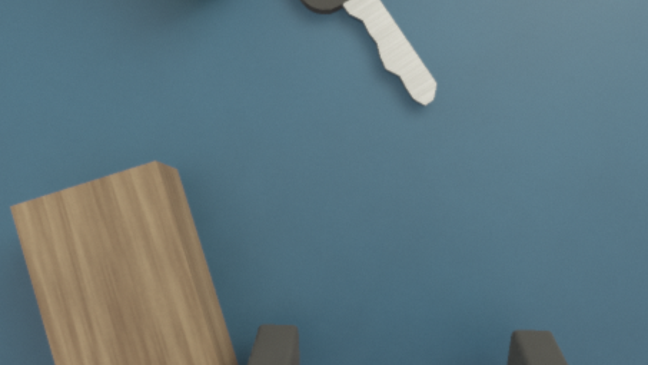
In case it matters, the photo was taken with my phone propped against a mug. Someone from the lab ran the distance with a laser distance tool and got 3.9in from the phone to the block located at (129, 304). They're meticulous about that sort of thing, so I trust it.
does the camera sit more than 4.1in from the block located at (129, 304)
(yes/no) No
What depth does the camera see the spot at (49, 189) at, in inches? 4.6in
